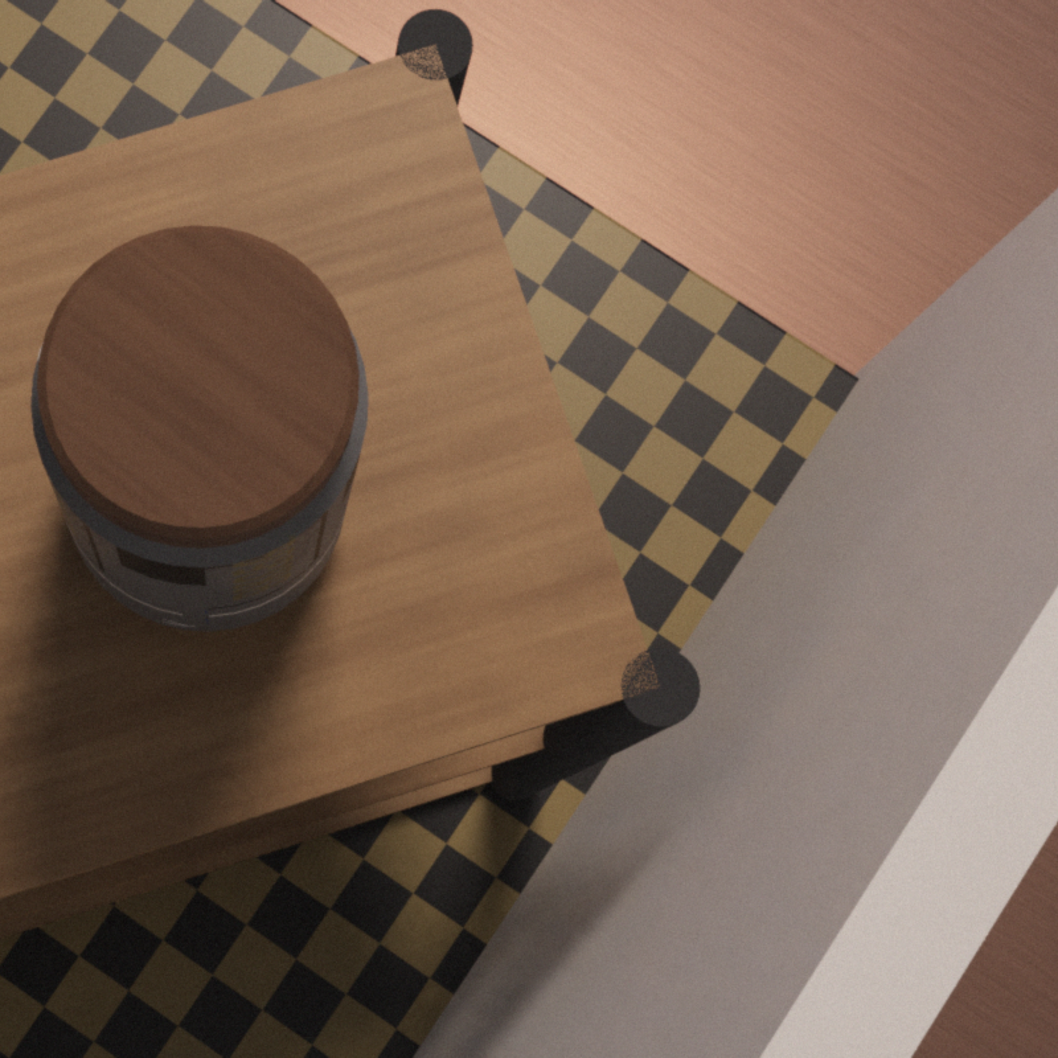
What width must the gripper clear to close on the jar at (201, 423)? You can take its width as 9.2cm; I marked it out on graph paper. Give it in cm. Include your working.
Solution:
Real size ≈ 9.2 cm, as given
There's nothing to calculate: the width is 9.2 cm.
